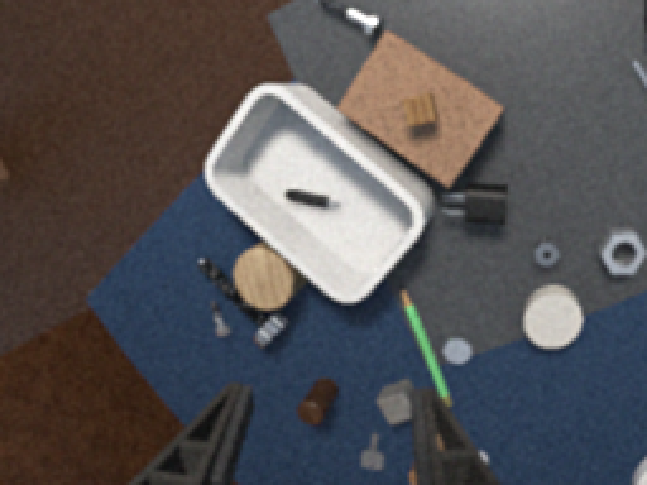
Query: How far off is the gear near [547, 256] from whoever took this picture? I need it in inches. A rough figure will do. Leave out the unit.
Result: 16
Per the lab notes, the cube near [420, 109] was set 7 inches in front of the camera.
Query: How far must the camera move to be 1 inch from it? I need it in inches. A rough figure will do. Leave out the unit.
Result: 6
